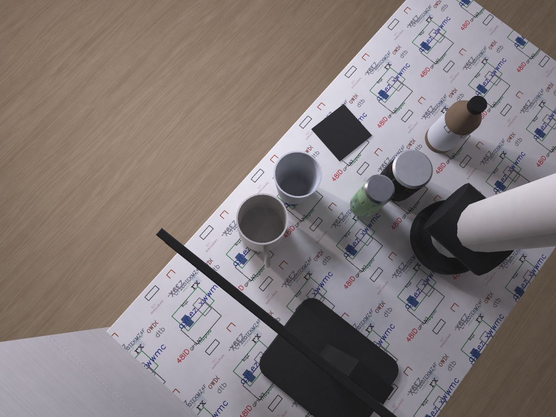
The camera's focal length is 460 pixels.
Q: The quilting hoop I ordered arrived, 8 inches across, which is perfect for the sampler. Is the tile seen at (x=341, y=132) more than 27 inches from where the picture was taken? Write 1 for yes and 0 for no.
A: 1
